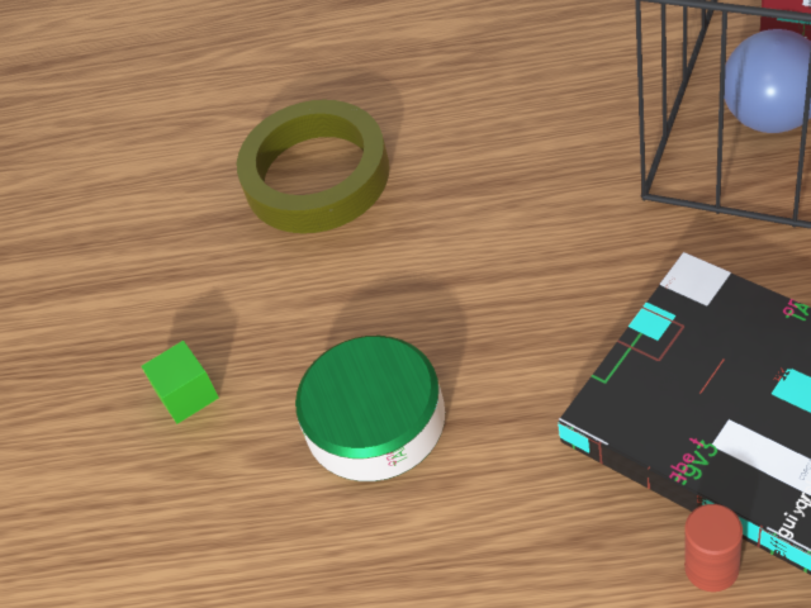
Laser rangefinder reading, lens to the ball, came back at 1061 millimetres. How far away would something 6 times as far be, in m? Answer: 6.366 m.
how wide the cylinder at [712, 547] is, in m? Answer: 0.035 m.
